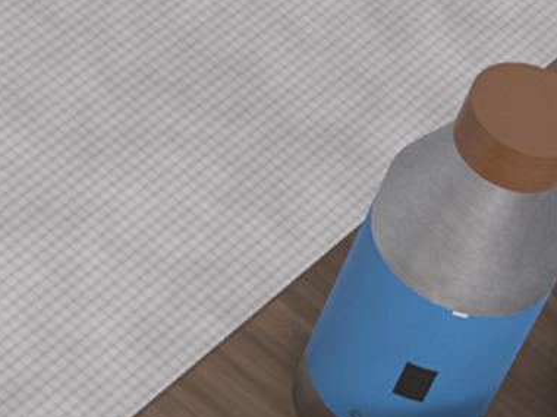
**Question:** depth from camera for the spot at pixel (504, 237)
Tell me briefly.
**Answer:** Estimated at 26.7 inches.

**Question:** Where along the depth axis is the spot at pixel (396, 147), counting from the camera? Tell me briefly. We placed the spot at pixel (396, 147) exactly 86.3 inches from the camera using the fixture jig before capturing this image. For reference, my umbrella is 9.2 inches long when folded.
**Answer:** That's 86.3 inches.

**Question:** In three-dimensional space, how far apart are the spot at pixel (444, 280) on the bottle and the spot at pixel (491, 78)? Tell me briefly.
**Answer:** Straight line: 2.1 inches.

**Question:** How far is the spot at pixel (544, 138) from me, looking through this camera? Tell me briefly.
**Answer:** It's 28.3 inches away.

